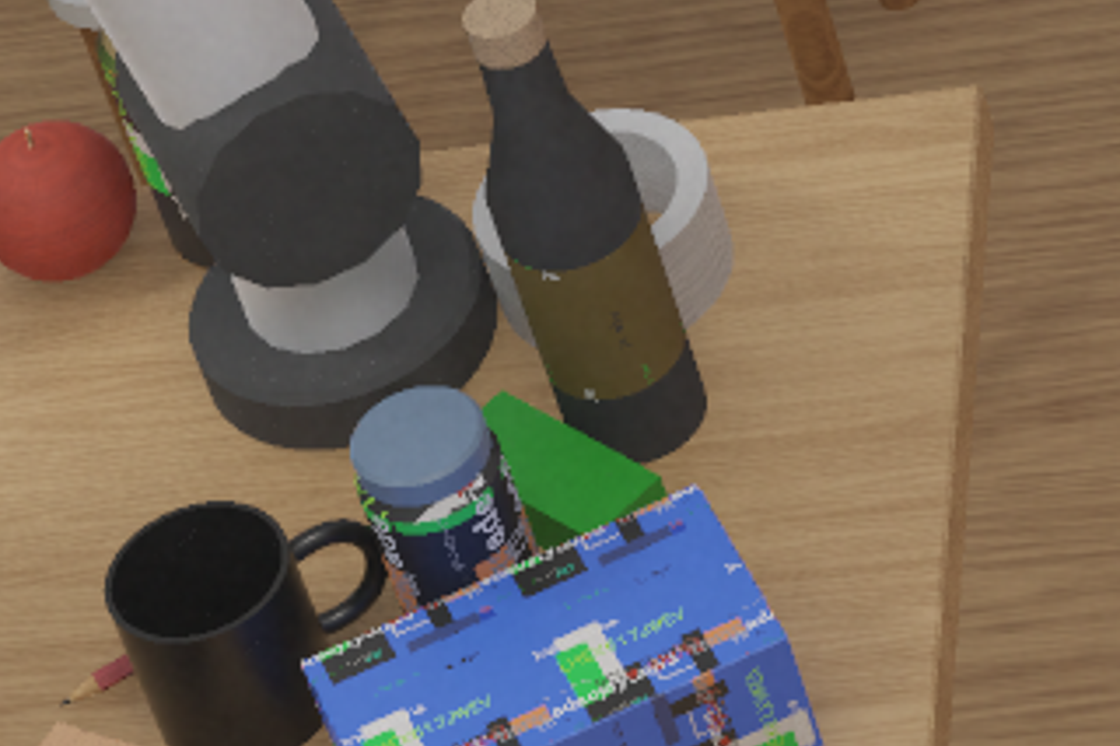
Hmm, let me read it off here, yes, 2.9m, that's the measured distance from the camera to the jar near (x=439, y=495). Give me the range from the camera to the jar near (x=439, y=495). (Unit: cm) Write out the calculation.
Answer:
Distance from the camera ≈ 290.0 cm (from the question)
No estimate is needed, so the answer is 290.0 cm.
